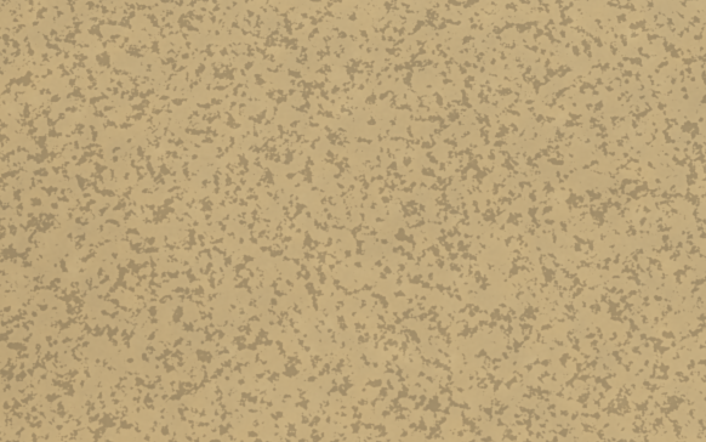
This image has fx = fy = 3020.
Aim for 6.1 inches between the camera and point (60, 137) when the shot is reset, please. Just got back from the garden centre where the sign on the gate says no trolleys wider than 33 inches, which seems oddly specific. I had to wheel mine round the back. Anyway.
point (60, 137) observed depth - 16.9 inches
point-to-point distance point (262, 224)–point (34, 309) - 1.3 inches
